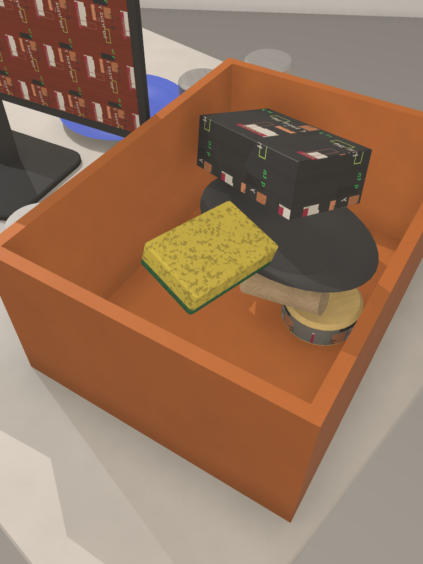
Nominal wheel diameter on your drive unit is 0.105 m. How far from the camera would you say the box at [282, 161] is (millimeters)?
521 mm.
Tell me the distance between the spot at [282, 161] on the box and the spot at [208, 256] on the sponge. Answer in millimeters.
126 mm.
